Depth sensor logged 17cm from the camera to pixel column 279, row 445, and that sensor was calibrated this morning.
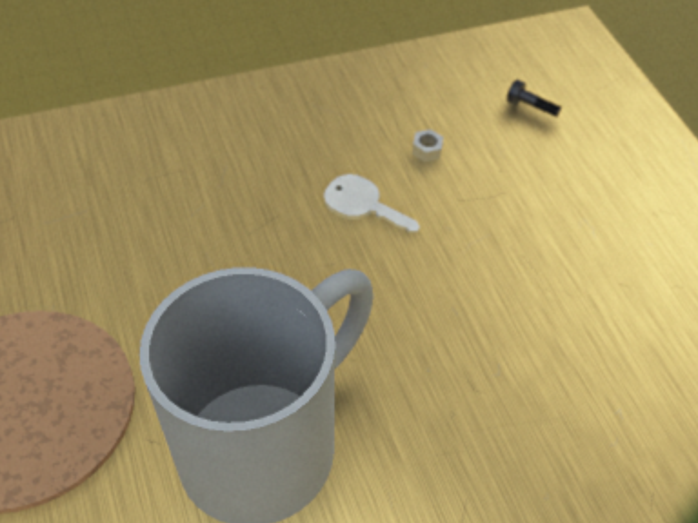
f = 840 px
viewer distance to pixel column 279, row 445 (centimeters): 17
